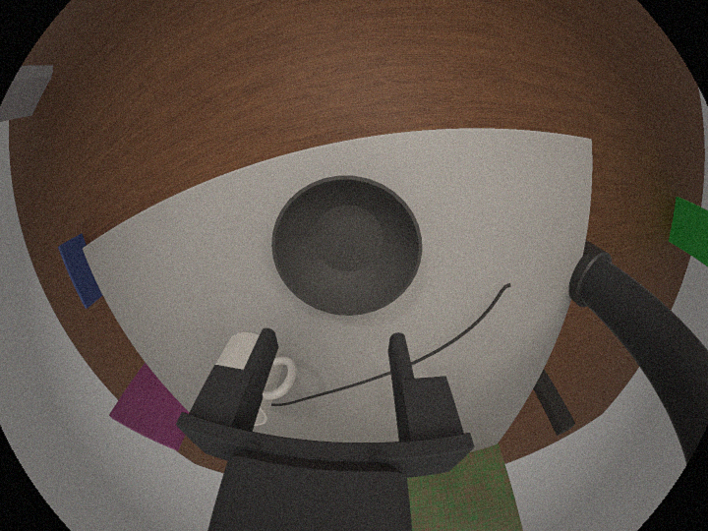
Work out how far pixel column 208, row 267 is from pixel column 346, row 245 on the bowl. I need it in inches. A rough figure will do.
6

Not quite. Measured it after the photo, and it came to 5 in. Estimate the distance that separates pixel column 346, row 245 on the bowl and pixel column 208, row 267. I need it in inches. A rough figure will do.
5

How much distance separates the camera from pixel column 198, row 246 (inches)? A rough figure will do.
7

